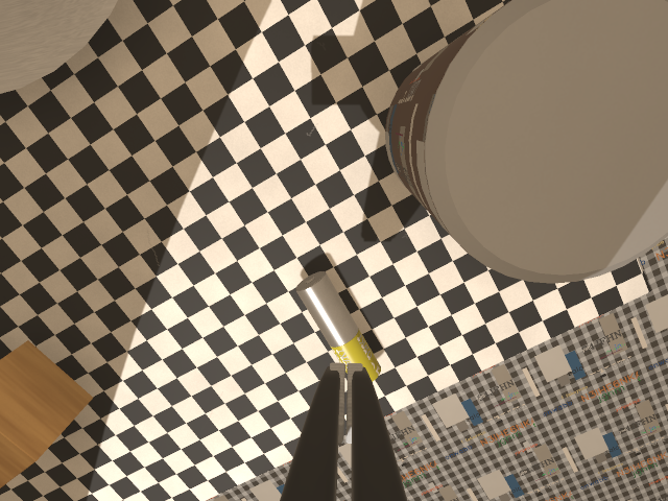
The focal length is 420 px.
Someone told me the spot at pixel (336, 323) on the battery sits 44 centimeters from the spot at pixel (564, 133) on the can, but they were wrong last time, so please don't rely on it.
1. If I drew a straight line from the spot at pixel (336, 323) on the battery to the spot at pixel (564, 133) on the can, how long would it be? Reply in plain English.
It's about 14.5 centimeters.
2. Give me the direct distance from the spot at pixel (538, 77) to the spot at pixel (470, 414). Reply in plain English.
roughly 130.4 centimeters
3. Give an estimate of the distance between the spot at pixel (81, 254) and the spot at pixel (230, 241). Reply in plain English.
It's about 8 centimeters.
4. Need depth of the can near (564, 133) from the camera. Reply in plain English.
I'd say 9.7 centimeters.
